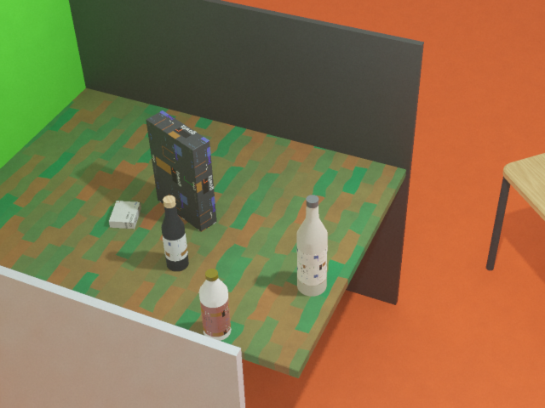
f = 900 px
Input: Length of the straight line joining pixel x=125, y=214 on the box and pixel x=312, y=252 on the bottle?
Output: 61 cm
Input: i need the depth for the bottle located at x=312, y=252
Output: 220 cm
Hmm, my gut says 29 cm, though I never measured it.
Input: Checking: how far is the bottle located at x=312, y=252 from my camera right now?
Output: 220 cm
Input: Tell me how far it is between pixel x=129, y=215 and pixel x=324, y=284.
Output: 61 cm
